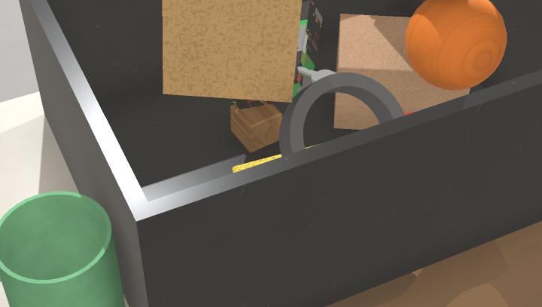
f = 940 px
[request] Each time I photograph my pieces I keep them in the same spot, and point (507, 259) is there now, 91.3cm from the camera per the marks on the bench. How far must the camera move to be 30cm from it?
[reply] Going by the figure you gave, it's 61.3cm.
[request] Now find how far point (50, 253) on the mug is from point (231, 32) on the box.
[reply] 25.8cm
